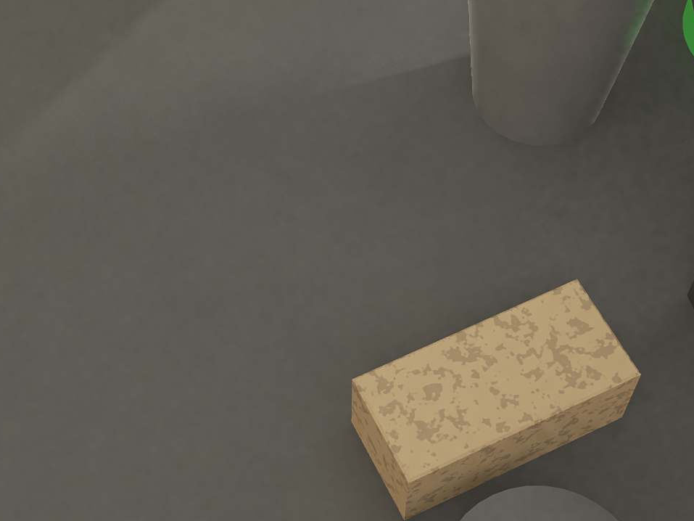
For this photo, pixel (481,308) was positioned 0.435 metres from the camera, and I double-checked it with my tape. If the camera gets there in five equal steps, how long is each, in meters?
0.087 metres
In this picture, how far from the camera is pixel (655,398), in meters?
0.419 metres
